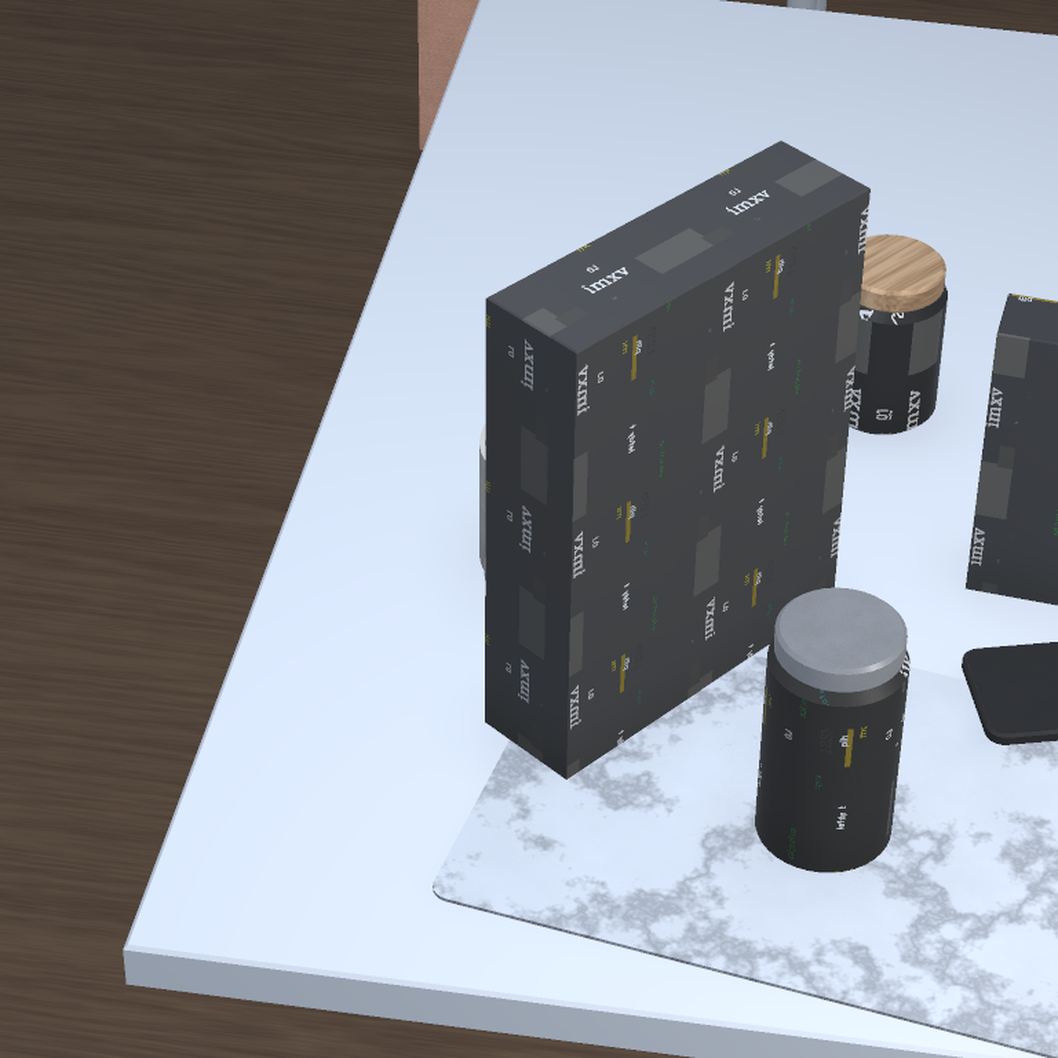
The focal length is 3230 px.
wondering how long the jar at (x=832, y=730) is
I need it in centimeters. Roughly 15 cm.
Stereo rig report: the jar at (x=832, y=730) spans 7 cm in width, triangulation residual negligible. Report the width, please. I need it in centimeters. 7 cm.
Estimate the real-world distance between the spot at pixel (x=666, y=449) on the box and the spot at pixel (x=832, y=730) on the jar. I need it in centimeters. Roughly 17 cm.
